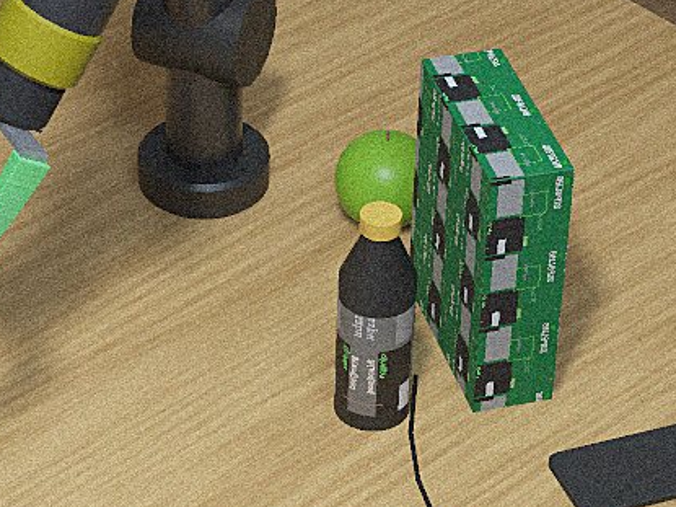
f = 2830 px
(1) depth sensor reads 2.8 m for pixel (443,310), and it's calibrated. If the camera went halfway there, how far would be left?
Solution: 1.4 m
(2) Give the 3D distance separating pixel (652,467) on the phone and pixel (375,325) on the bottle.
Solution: about 0.3 m
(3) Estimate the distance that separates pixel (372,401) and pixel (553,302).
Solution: about 0.2 m
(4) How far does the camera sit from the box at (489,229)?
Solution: about 2.6 m
